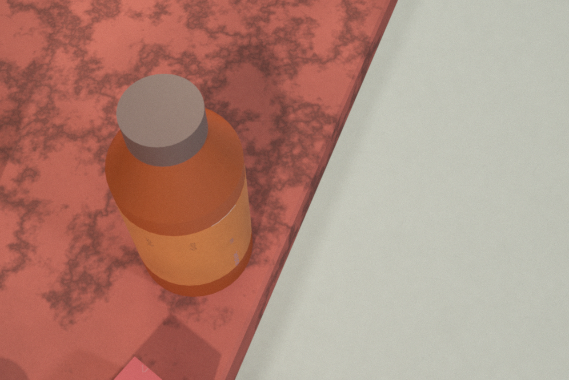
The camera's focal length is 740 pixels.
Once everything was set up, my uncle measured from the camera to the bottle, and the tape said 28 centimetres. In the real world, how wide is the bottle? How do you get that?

Depth = 28.0 cm, as given
Edges: (120, 212), (243, 156)
Apparent span = √((243 - 120)² + (212 - 156)²) = 135 px
Actual span = depth × apparent span / focal length = 28.0 × 135 / 740 = 5.1 cm
